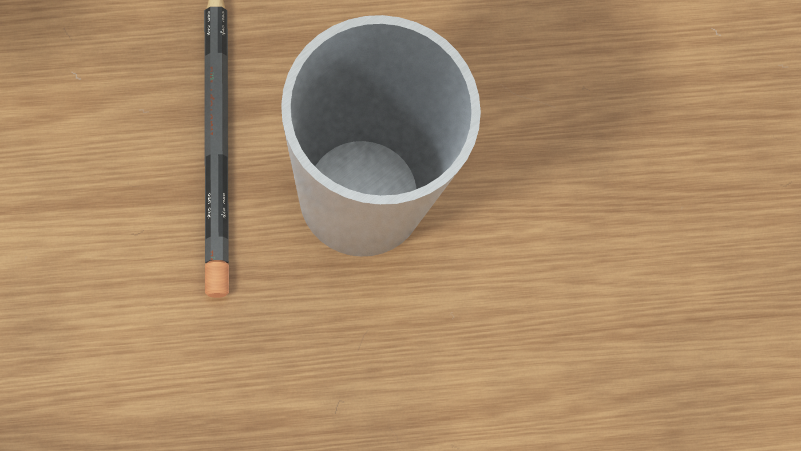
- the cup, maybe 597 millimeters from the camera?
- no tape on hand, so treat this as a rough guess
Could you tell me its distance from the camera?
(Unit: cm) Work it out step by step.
Real span: about 6.4 cm
Endpoints: (289, 69), (445, 187)
Span in pixels = sqrt((445 - 289)^2 + (187 - 69)^2) = 196 px
Focal length: about 2470 px
Distance = focal length * real span / span in pixels = 2470 * 6.4 / 196 = 80.7 cm
